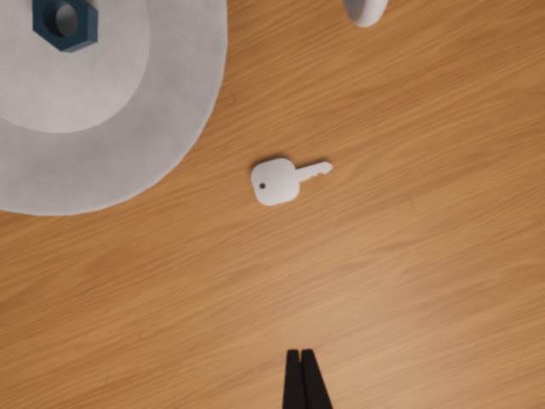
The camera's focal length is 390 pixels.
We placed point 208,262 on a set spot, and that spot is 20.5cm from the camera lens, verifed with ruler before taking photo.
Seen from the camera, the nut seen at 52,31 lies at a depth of 15.6cm.
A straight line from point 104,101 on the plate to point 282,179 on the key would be 8.8cm long.
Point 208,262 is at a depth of 20.5cm.
